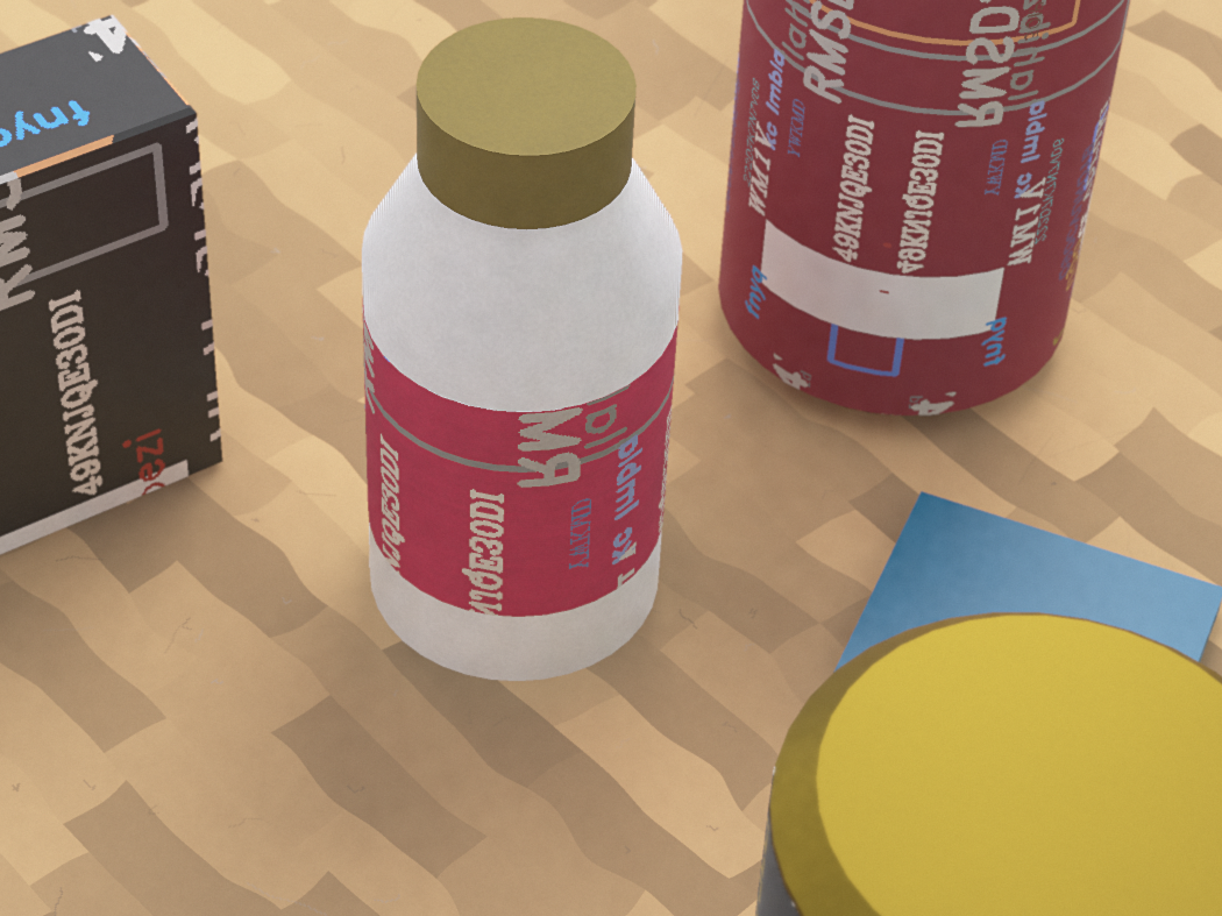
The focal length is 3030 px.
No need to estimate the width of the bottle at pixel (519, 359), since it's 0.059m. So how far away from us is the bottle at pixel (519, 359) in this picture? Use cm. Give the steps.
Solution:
True span ≈ 5.9 cm (your figure)
Opposite edges: (363, 349), (675, 349)
Span in pixels = 675 - 363 = 312 px
Distance = focal length * true span / span in pixels = 3030 * 5.9 / 312 = 57.3 cm
